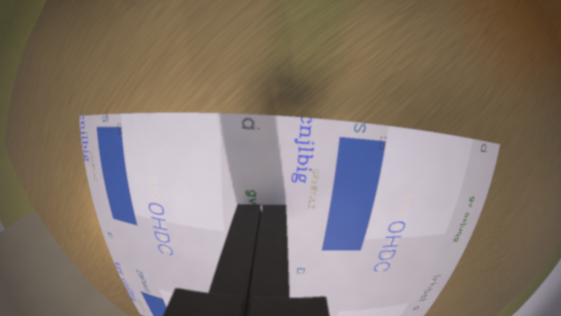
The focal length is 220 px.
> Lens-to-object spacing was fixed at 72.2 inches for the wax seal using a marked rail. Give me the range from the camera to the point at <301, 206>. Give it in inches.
Approximately 4.5 inches
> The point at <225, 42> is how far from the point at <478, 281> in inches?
Approximately 11.8 inches
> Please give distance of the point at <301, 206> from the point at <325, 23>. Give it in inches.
Approximately 3.7 inches
